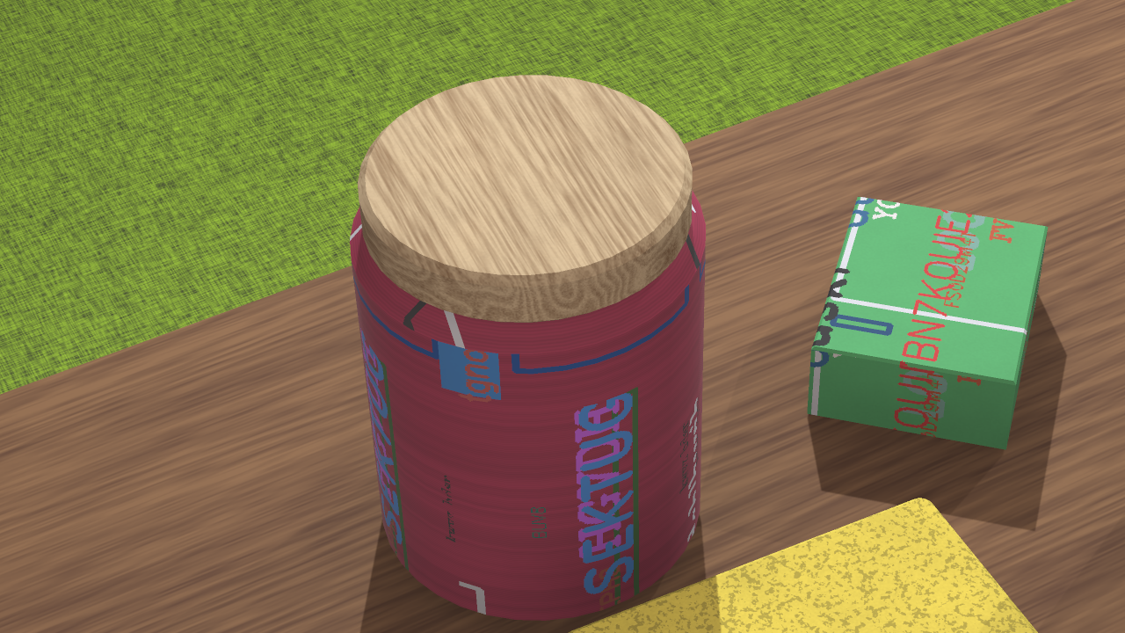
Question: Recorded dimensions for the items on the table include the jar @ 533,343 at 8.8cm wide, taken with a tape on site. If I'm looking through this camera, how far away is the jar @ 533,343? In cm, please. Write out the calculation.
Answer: Physical size: about 8.8 cm, as given
Edge pixels: (362, 347), (702, 347)
Apparent size = 702 - 362 = 340 px
Focal length: about 2230 px
Distance from the camera = focal length * physical size / apparent size = 2230 * 8.8 / 340 = 57.7 cm
